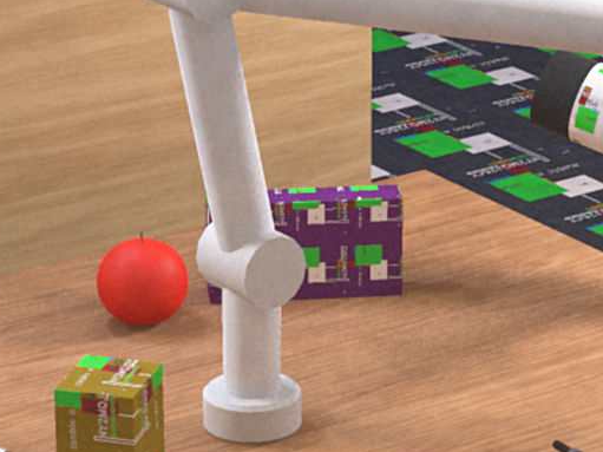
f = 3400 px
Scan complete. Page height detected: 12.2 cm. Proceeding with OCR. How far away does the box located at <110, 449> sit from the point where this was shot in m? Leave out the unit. 2.61
